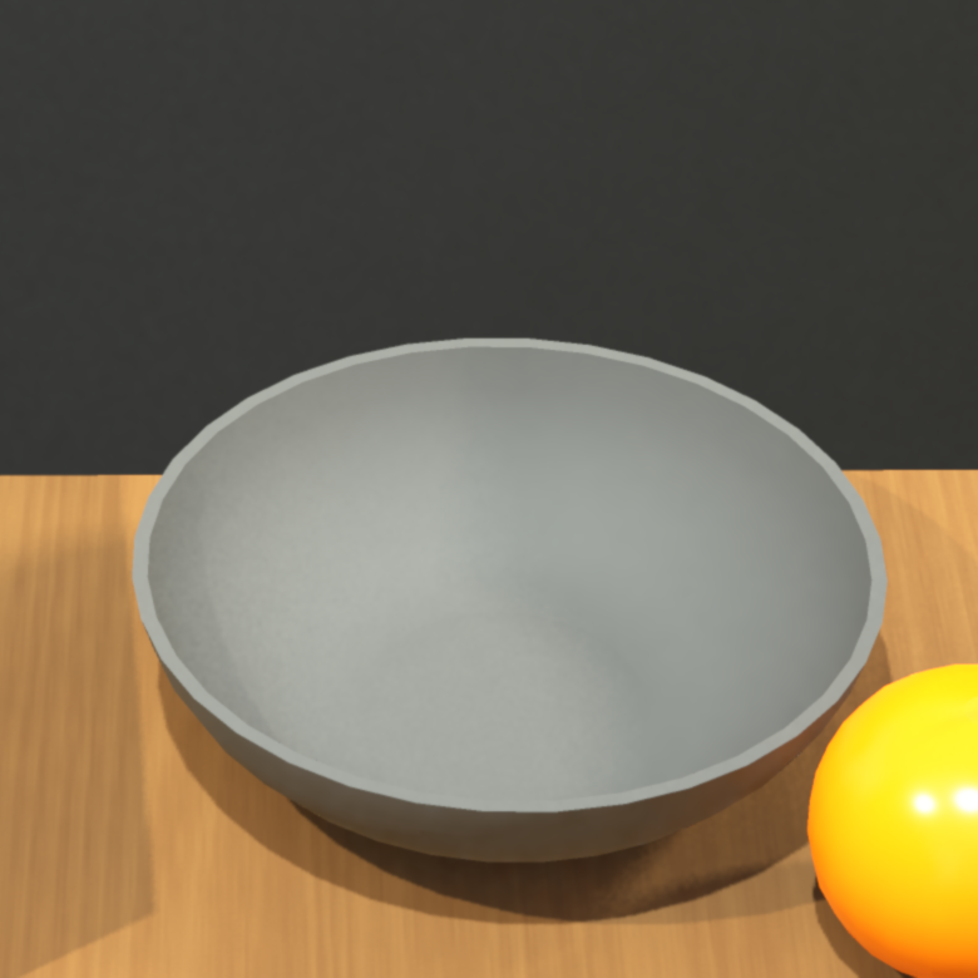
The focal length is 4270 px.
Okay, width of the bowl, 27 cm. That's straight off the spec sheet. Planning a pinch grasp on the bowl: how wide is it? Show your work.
Real size = 27.0 cm (from the question)
So the width is 27.0 cm.
